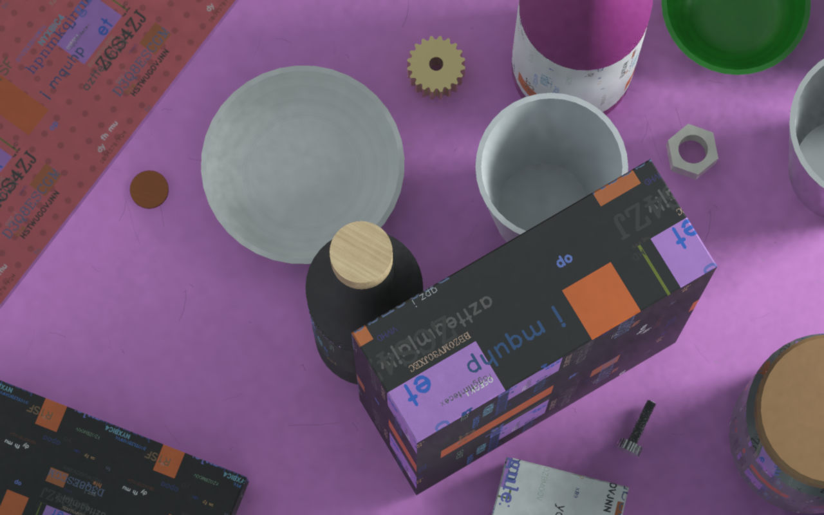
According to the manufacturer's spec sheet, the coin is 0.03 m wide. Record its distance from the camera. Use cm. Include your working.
Real size ≈ 3.0 cm (as stated)
Edge pixels: (130, 189), (168, 189)
Apparent size = 168 - 130 = 38 px
Focal length ≈ 2880 px
Depth = focal length · real size / apparent size = 2880 · 3.0 / 38 = 227.4 cm
